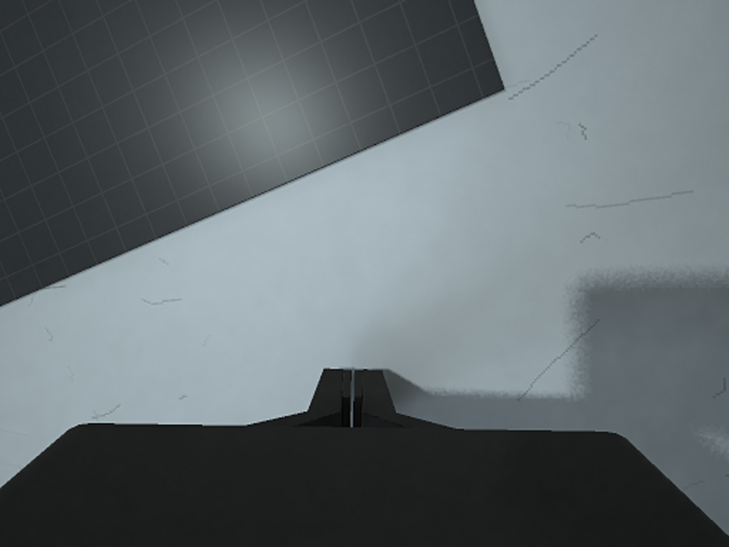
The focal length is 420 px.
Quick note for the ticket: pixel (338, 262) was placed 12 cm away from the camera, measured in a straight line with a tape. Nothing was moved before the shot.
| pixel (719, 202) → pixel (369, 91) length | 9 cm |
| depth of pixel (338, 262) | 12 cm |
